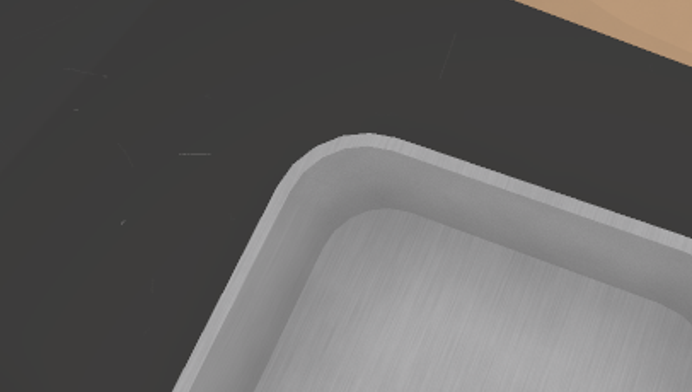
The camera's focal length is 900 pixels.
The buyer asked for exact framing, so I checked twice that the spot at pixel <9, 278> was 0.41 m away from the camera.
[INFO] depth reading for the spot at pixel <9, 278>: 0.41 m
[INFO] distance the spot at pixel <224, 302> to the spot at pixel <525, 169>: 0.147 m
